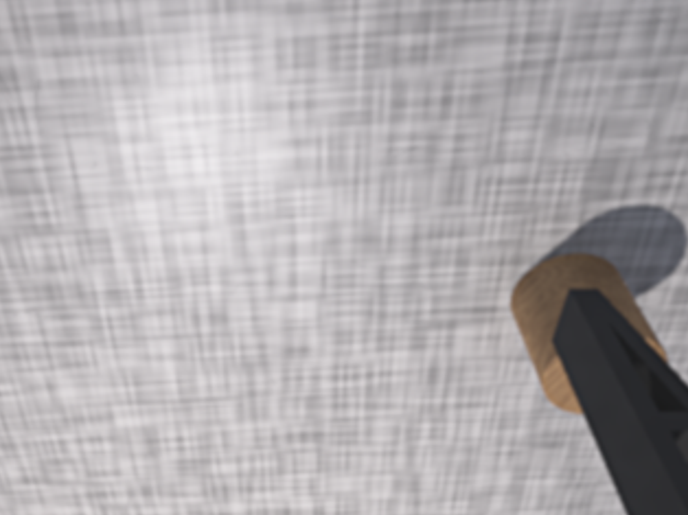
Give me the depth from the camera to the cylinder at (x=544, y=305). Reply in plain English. It's about 43 cm away.
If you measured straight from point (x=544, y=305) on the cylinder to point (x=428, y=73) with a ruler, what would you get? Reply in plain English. ~13.2 cm
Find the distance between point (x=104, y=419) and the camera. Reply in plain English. 49 cm from the camera.
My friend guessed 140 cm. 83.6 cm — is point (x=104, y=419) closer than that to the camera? Yes
